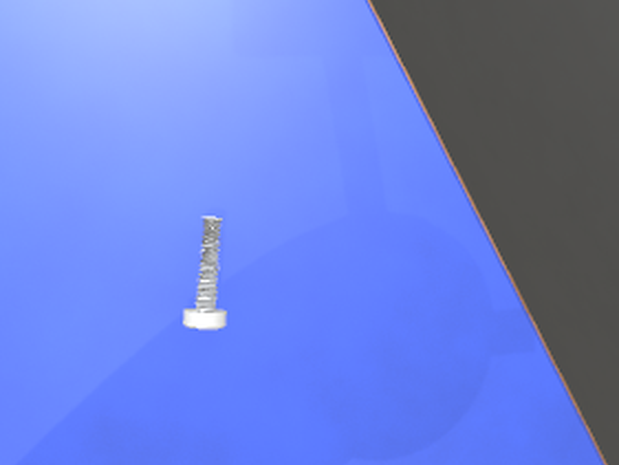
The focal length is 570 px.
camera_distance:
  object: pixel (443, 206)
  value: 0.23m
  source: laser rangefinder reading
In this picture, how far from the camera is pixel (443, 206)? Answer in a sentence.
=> Pixel (443, 206) has a depth from the camera of 0.23m.
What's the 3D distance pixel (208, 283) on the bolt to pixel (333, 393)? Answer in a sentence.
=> The direct distance between pixel (208, 283) on the bolt and pixel (333, 393) works out to 0.06m.
